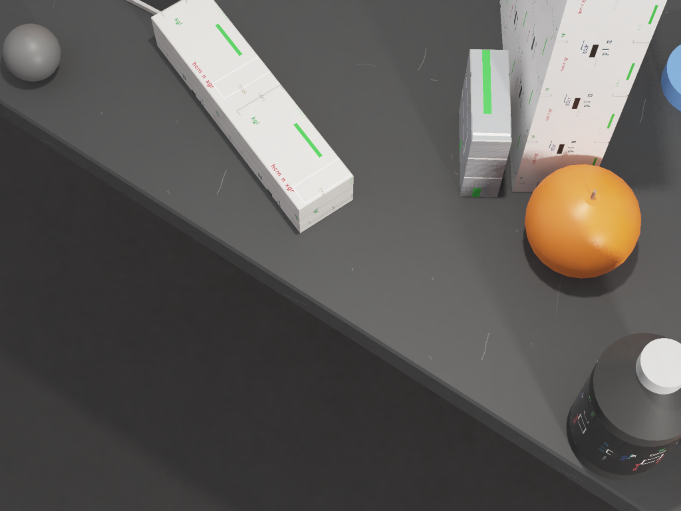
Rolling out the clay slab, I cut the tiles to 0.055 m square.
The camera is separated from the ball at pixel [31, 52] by 0.954 m.
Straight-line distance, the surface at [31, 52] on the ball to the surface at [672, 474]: 0.545 m.
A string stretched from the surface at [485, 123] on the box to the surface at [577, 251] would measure 0.106 m.
